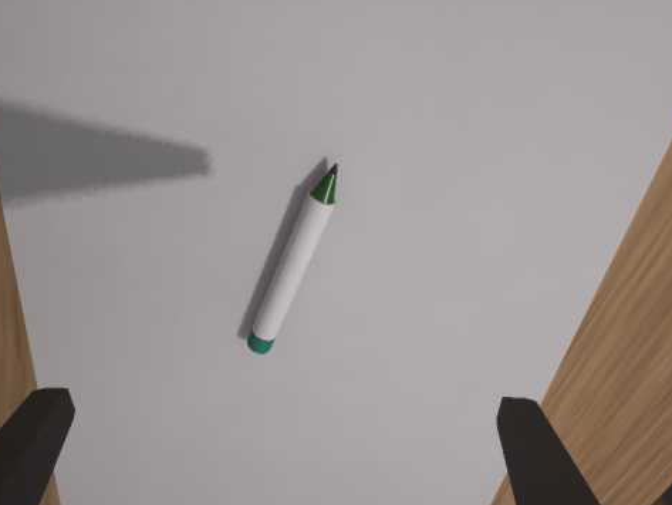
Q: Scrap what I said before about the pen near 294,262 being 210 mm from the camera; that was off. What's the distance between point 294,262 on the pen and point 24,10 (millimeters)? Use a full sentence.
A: The direct distance between point 294,262 on the pen and point 24,10 works out to 120 millimeters.
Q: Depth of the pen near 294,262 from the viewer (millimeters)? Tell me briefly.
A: The pen near 294,262 sits 215 millimeters from the camera.
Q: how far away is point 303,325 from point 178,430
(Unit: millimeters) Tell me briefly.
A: The distance from point 178,430 to point 303,325 is 93 millimeters.
